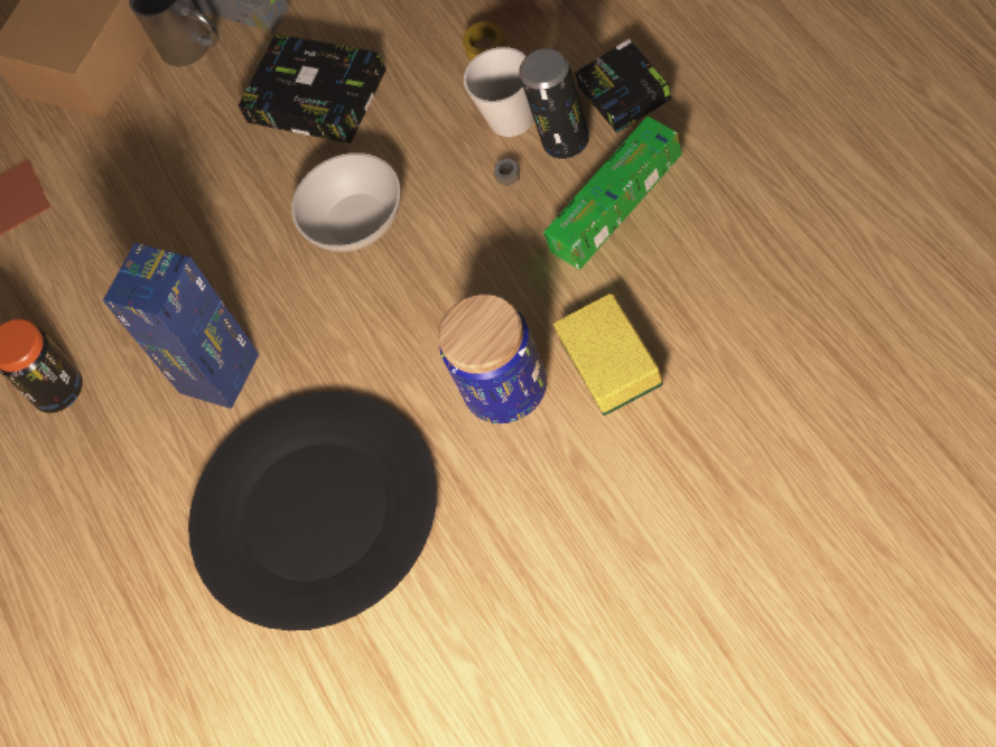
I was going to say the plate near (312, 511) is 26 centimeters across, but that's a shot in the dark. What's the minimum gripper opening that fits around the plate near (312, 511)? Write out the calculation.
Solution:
Distance from the camera: about 169.5 cm
Endpoints: (220, 603), (404, 419)
Apparent size = sqrt((404 - 220)^2 + (603 - 419)^2) = 260 px
Focal length: about 1680 px
Physical size = distance from the camera * apparent size / focal length = 169.5 * 260 / 1680 = 26.2 cm
